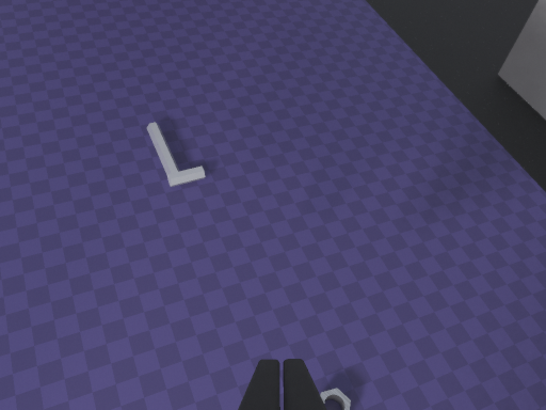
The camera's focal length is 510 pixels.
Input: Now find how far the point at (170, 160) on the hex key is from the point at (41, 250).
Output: 8.2 centimetres
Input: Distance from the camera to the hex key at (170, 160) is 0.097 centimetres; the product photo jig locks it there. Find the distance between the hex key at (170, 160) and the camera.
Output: It looks closer to 28.7 centimetres, so I'd double-check that 0.097 centimetres.
